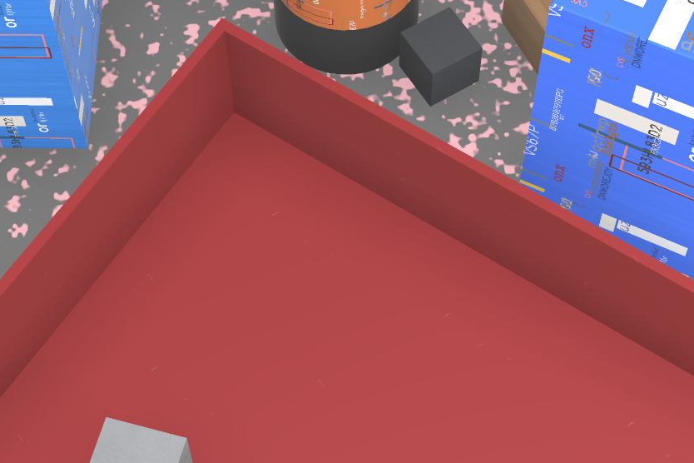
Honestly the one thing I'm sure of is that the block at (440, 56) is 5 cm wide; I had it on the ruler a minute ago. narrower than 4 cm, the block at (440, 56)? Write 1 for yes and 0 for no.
0
